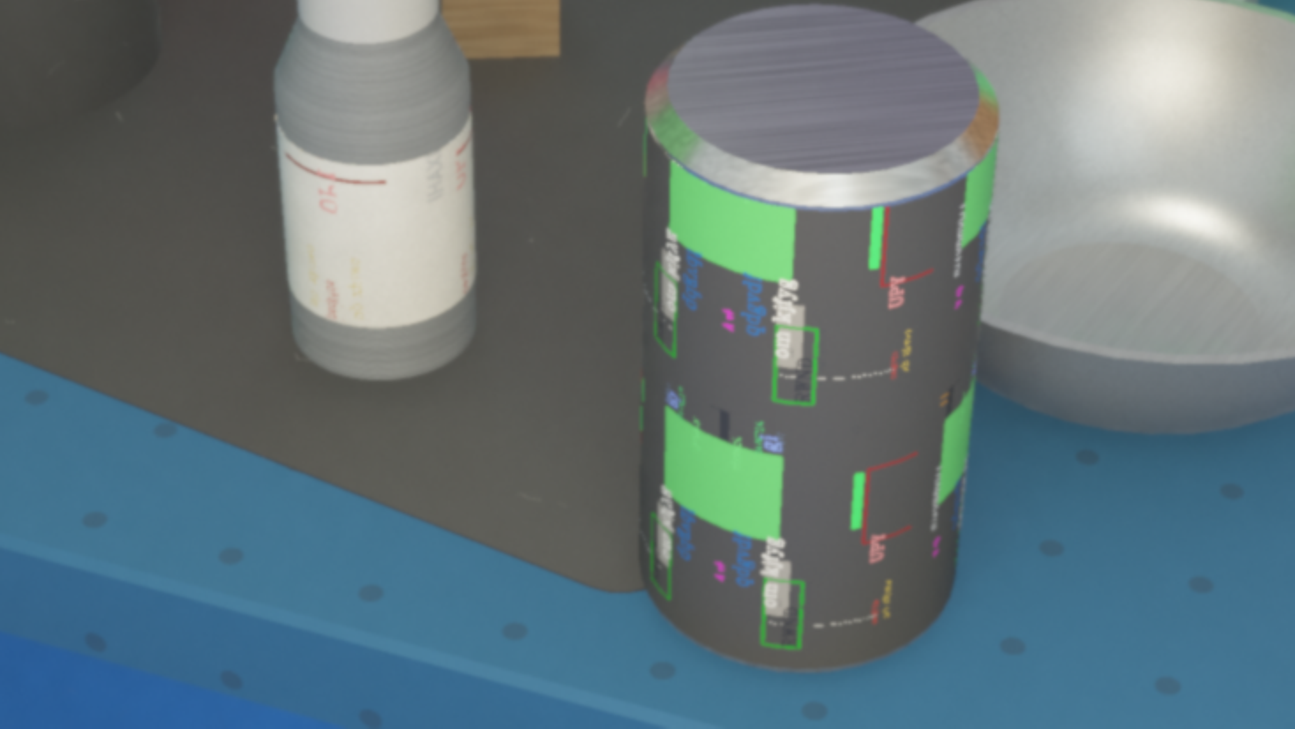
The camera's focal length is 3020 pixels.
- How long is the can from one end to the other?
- 133 mm.
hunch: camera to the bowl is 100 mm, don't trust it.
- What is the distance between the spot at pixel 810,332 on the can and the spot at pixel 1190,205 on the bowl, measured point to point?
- 205 mm.
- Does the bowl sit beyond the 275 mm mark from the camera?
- Yes.
